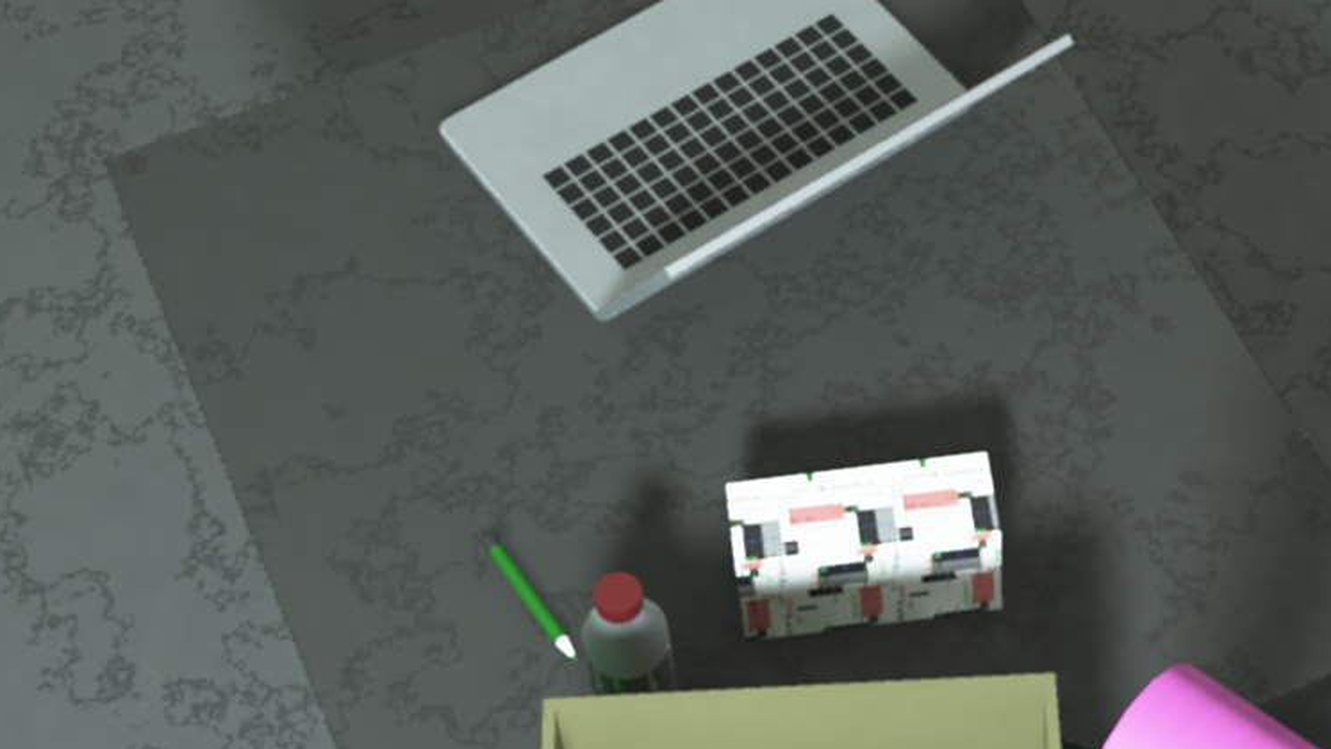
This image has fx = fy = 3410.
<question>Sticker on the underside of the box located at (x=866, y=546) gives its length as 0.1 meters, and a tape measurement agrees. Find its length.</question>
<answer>It's 0.1 meters long.</answer>
